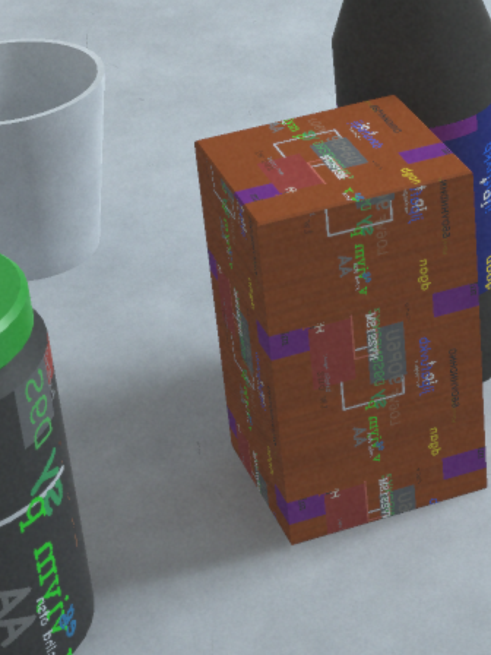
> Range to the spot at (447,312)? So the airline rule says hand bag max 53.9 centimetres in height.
67.7 centimetres
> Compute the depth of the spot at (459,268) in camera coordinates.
66.9 centimetres
